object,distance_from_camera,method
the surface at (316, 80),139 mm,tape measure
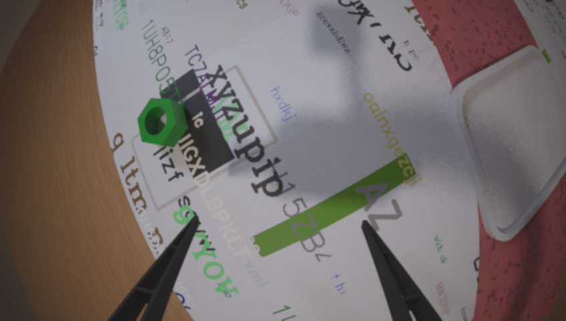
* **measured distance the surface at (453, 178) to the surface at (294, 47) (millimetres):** 142
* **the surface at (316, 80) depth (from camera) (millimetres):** 139
